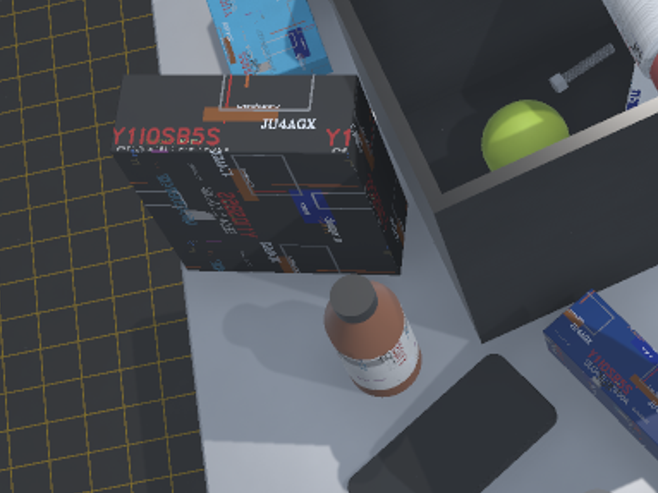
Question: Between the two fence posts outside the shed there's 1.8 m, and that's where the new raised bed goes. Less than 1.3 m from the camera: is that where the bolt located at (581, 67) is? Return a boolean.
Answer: False

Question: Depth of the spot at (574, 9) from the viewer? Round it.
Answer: 1.5 m

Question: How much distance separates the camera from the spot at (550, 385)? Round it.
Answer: 1.5 m

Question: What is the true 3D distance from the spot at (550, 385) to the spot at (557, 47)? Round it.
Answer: 0.3 m

